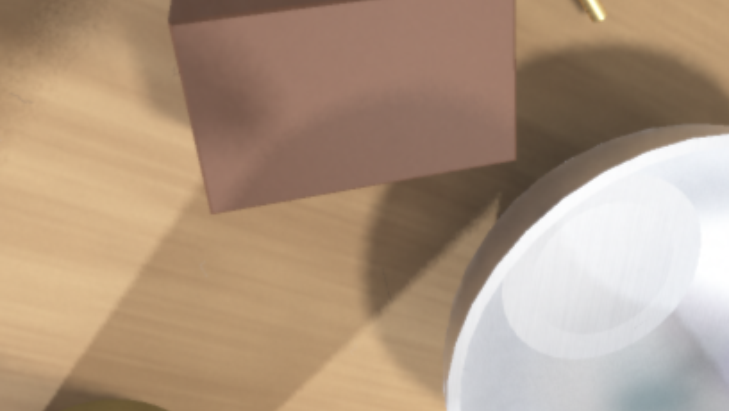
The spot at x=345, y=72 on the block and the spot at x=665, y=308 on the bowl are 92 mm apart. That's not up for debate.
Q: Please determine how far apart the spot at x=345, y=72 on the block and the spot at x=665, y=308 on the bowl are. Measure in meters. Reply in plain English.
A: The vector from the spot at x=345, y=72 on the block to the spot at x=665, y=308 on the bowl has a length of 0.092m.
